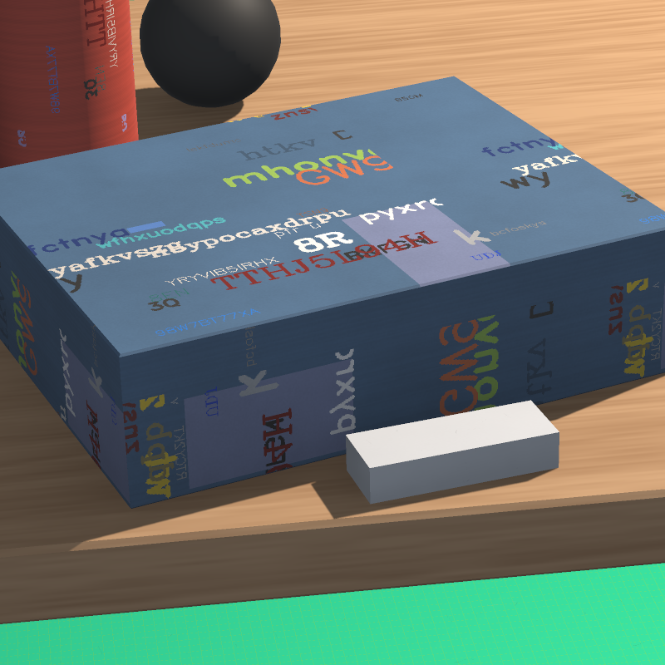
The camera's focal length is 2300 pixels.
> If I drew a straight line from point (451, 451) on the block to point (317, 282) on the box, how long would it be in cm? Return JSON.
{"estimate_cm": 7.6}
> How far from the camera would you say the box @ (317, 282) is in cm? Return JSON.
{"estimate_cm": 80.6}
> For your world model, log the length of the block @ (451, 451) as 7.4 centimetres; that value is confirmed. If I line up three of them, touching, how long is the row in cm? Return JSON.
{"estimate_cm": 22.2}
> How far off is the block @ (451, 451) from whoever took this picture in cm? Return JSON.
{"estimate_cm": 78.8}
